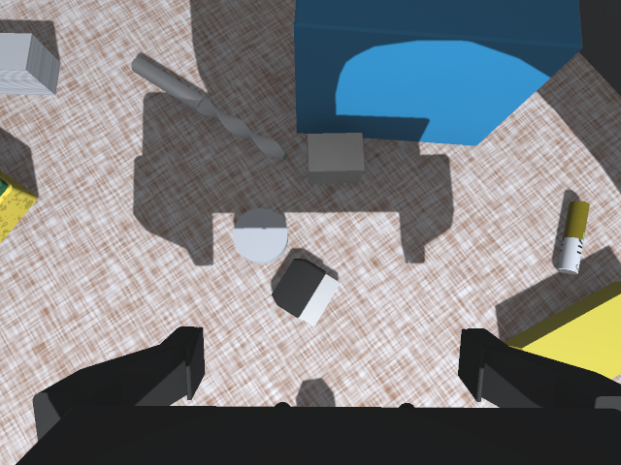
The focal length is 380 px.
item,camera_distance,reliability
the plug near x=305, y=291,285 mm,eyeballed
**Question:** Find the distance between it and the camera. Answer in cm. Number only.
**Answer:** 21.3

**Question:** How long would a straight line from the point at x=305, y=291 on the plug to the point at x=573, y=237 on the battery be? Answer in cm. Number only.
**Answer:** 16.2

